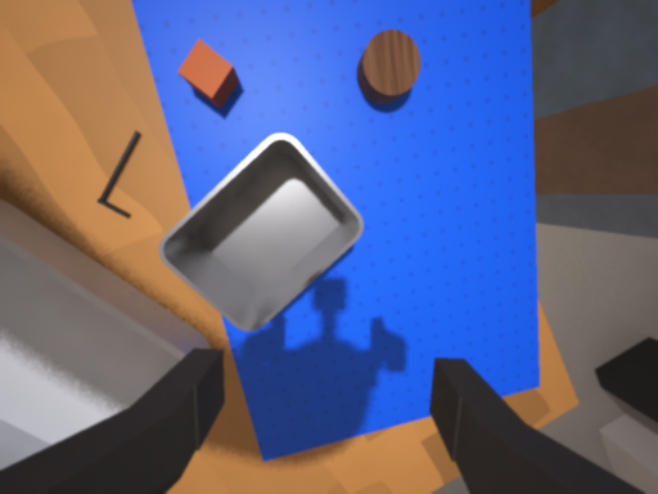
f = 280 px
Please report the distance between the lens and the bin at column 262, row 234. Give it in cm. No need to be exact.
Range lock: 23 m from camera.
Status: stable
That 23 m doesn't fit this picture. I'd estimate 23 cm.

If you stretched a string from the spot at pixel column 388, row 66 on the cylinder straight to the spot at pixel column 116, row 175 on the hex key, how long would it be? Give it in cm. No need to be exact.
about 22 cm

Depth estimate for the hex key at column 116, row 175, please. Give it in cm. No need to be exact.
about 21 cm

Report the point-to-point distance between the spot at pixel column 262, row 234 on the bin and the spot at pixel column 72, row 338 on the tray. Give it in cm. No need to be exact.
about 18 cm

